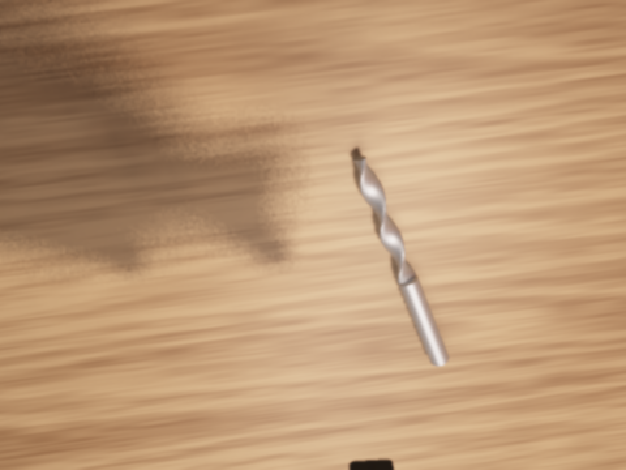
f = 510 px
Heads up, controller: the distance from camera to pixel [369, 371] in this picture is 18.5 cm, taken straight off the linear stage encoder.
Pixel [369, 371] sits 18.5 cm from the camera.
